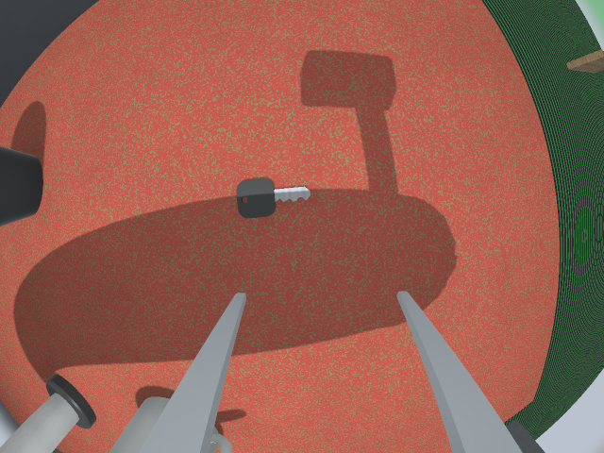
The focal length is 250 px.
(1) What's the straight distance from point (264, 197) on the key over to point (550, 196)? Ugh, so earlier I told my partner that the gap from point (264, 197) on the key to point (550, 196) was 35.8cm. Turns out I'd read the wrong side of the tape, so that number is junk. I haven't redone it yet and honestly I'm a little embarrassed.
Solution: Roughly 26.1cm.
